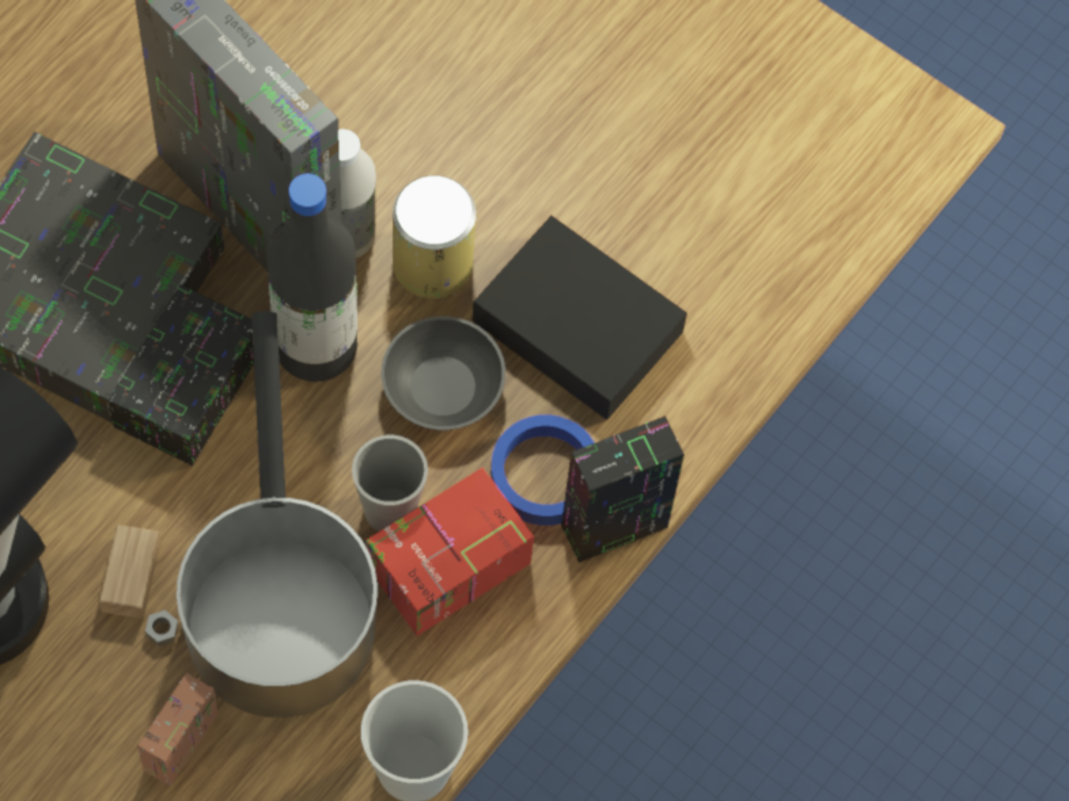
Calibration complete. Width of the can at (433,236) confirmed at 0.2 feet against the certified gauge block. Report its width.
0.2 feet
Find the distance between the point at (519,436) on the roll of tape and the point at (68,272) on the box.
Approximately 1.2 feet
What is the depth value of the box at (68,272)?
Approximately 7.8 feet
